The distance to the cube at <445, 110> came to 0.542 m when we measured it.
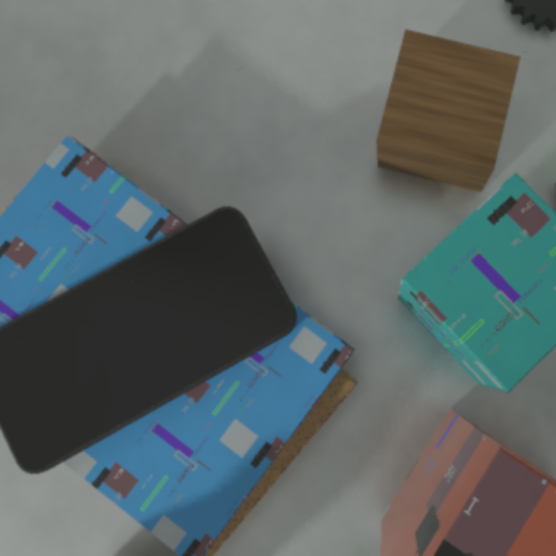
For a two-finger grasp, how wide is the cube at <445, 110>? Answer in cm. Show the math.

Distance = 54.2 cm (as stated)
Opposite edges: (388, 97), (503, 125)
Apparent size = √((503 - 388)² + (125 - 97)²) = 118 px
Focal length ≈ 860 px
Real size = distance × apparent size / focal length = 54.2 × 118 / 860 = 7.4 cm
